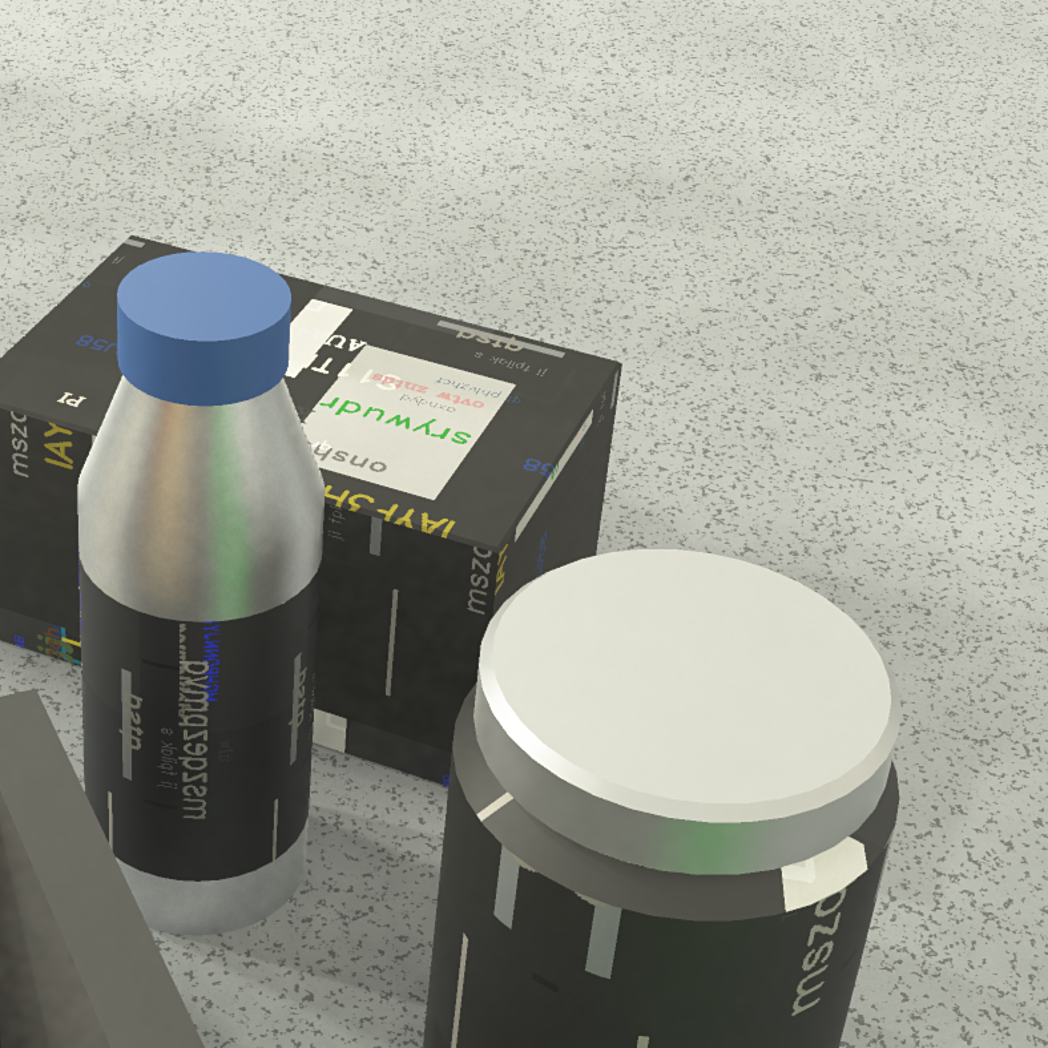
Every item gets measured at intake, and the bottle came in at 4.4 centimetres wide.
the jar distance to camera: 36 centimetres
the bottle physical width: 4.4 centimetres
